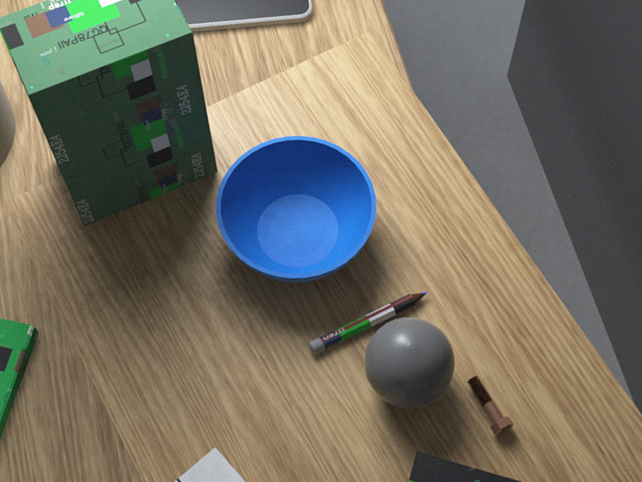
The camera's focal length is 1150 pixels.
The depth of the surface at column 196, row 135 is 76 centimetres.
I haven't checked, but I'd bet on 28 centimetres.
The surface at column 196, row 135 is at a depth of 76 centimetres.
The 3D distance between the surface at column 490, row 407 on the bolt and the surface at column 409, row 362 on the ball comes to 7 centimetres.
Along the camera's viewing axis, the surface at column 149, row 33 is 67 centimetres out.
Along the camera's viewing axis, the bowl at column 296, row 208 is 80 centimetres out.
